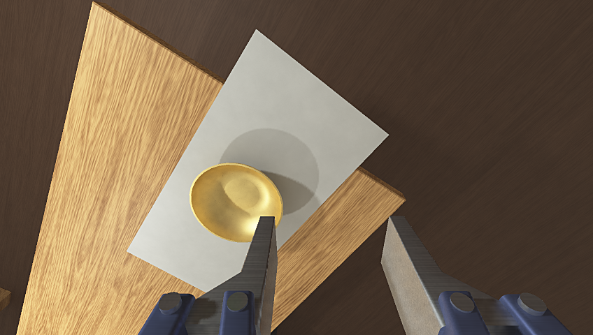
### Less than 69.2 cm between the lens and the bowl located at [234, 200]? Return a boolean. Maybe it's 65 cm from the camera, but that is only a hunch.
true

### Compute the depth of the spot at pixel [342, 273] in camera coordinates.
approximately 137.7 cm

